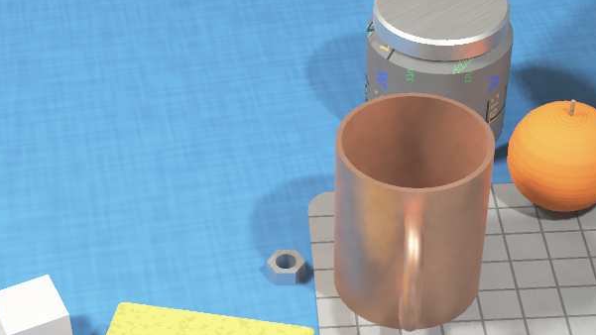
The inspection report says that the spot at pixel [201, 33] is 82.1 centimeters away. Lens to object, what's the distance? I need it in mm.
The depth is 821 millimeters.

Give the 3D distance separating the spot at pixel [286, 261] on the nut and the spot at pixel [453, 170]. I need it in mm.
Straight line: 91 millimeters.

